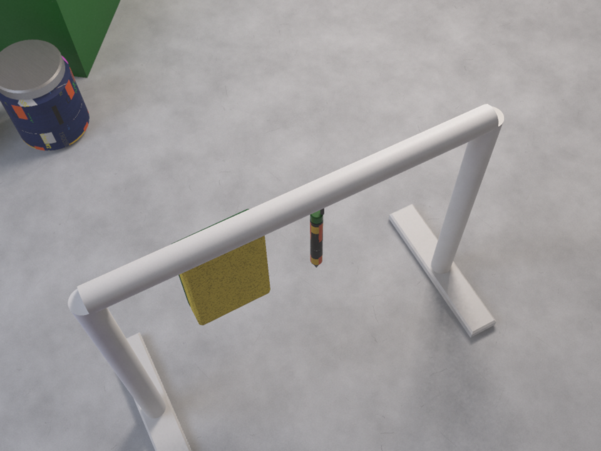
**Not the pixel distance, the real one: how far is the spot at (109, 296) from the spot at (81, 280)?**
32 cm

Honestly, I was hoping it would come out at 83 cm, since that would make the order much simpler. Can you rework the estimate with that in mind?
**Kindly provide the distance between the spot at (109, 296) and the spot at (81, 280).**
32 cm

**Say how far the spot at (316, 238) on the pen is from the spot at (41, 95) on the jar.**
39 cm

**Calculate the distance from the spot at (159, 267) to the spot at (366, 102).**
48 cm

